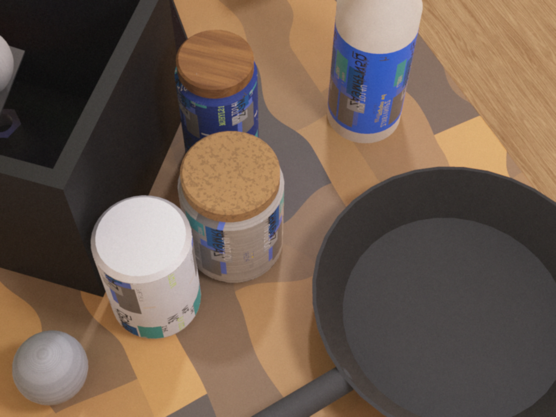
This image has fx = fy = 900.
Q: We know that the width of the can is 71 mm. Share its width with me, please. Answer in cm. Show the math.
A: True size = 7.1 cm, as given
There's nothing to calculate: the width is 7.1 cm.
